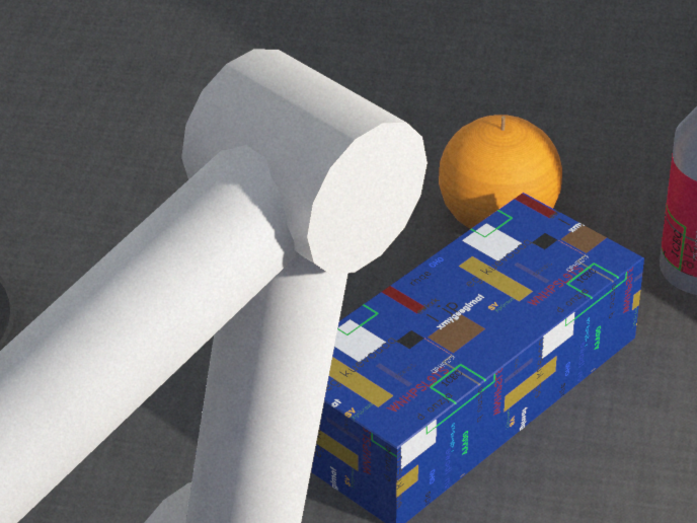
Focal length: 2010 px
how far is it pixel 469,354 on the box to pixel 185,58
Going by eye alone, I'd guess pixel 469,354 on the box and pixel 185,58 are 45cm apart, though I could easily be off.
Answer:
Around 46.3cm.
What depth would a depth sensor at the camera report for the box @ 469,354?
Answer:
Around 119cm.
